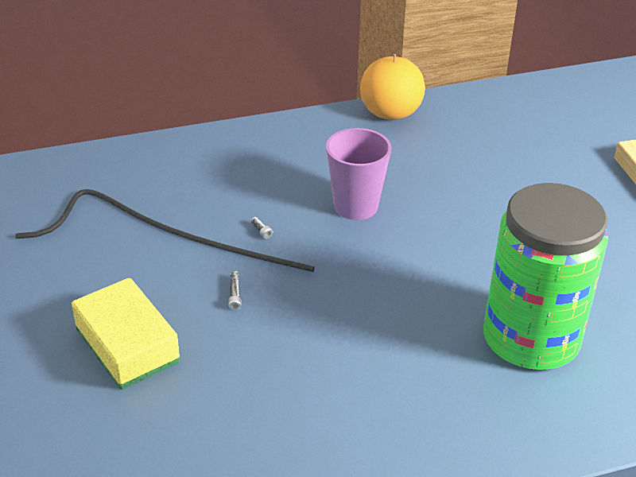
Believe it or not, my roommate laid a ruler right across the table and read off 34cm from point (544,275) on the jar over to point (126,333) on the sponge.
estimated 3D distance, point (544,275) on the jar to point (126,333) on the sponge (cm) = 34
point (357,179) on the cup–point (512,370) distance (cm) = 23.6
